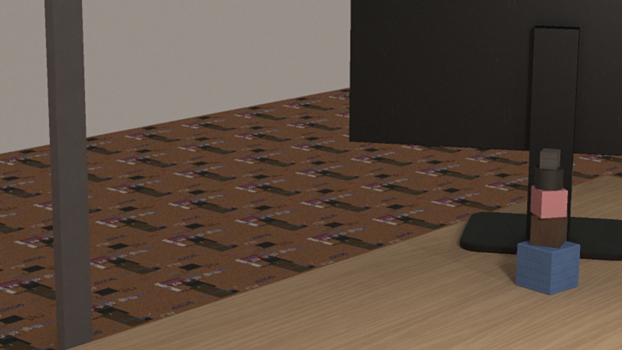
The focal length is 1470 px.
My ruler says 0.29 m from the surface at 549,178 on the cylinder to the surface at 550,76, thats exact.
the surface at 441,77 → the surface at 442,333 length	0.62 m
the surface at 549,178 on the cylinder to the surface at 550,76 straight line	0.29 m
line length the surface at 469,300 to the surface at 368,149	6.48 m
